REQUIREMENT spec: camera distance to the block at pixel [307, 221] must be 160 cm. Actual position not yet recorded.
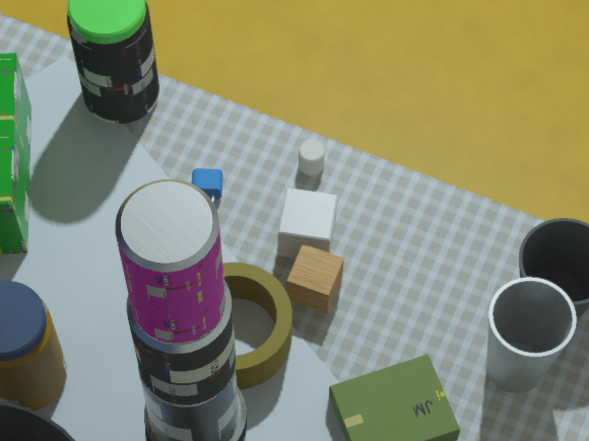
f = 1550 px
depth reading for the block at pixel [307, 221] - 138.4 cm
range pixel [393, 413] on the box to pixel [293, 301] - 14.7 cm
